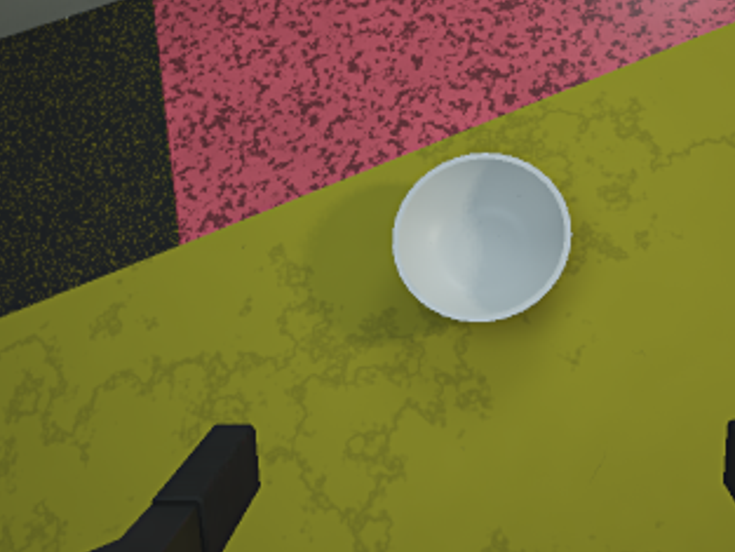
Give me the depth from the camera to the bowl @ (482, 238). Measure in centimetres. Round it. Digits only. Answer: 33
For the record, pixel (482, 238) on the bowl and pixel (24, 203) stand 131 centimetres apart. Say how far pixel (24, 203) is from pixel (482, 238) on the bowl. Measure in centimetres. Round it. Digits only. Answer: 131
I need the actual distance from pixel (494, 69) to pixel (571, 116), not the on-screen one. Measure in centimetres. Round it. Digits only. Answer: 6
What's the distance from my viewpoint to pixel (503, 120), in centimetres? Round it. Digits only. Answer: 35
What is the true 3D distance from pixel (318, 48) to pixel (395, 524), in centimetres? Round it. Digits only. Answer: 27
